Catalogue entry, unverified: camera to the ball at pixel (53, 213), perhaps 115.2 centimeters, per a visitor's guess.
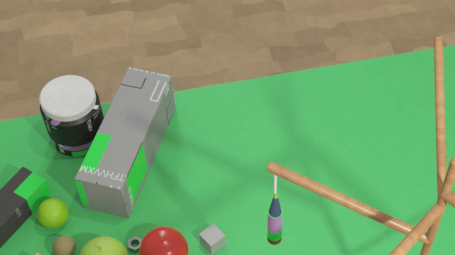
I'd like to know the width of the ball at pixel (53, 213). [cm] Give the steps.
Distance from the camera ≈ 112.1 cm
Opposite edges: (42, 224), (63, 202)
Size in the image = sqrt((63 - 42)^2 + (224 - 202)^2) = 30 px
Focal length ≈ 800 px
Actual size = distance from the camera * size in the image / focal length = 112.1 * 30 / 800 = 4.2 cm
